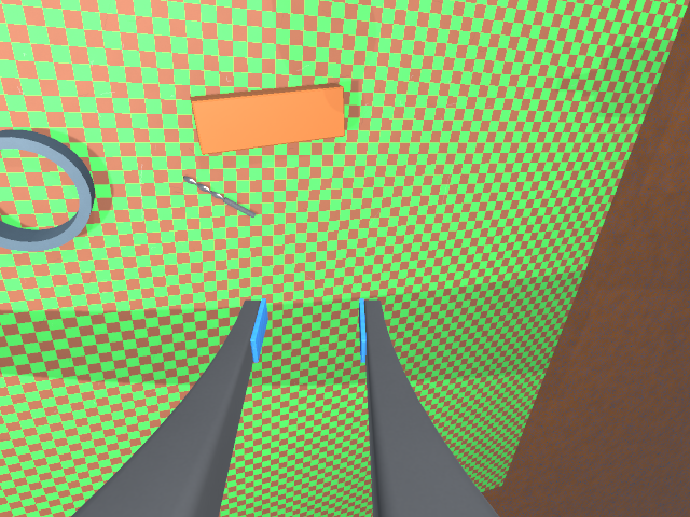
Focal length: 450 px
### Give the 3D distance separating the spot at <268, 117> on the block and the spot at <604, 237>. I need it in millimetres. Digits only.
1653

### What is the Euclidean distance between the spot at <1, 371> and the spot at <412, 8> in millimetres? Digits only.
514

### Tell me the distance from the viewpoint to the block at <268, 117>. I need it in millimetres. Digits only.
377

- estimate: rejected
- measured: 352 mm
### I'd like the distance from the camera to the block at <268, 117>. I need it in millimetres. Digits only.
352

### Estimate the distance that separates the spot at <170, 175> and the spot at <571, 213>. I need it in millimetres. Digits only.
469

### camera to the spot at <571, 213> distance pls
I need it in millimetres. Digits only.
559

